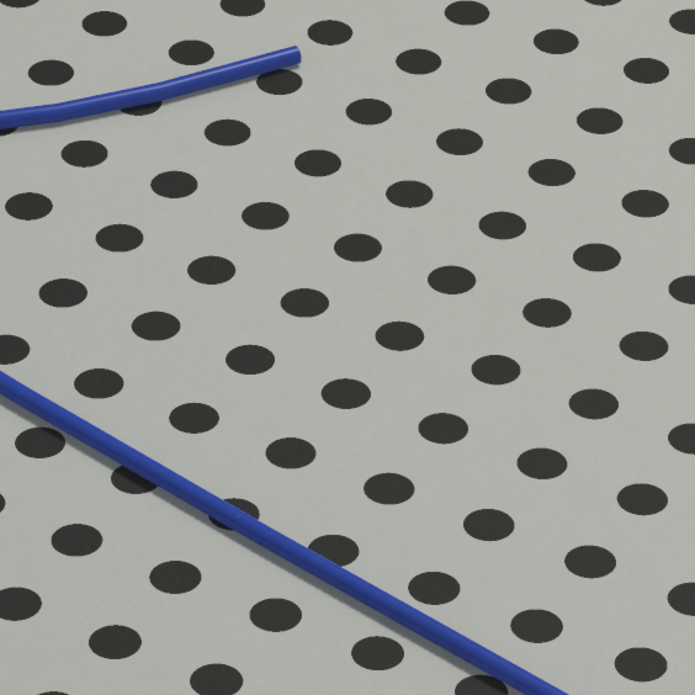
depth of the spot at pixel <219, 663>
904 mm

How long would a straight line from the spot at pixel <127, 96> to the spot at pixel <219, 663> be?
166 mm

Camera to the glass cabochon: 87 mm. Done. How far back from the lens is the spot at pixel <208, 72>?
1039 mm

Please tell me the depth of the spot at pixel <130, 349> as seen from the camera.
974 mm

